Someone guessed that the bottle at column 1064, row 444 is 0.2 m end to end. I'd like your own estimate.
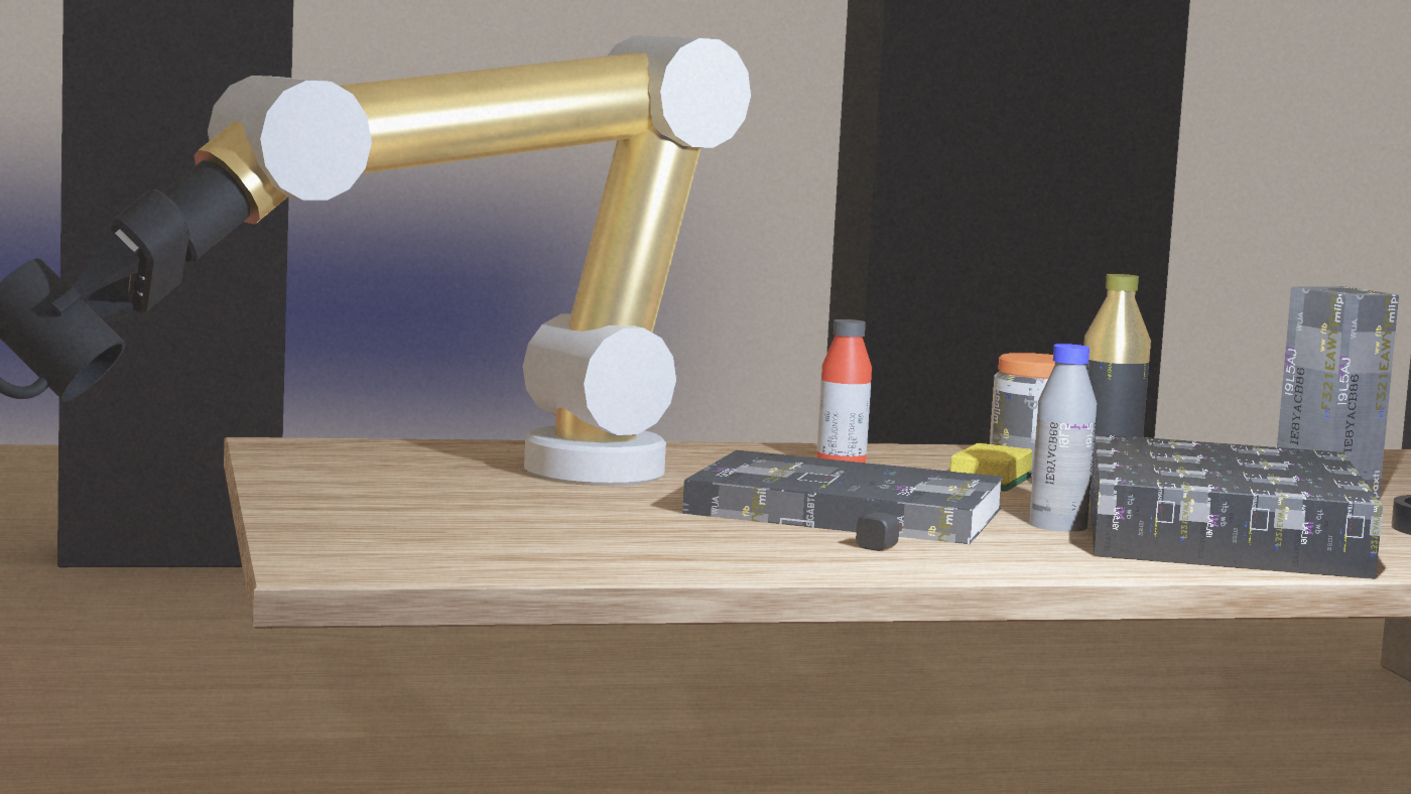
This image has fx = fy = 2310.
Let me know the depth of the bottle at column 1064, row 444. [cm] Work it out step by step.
Actual size ≈ 15.7 cm
Edges: (1057, 530), (1071, 345)
Apparent size = sqrt((1071 - 1057)^2 + (530 - 345)^2) = 186 px
Depth = focal length * actual size / apparent size = 2310 * 15.7 / 186 = 195.0 cm
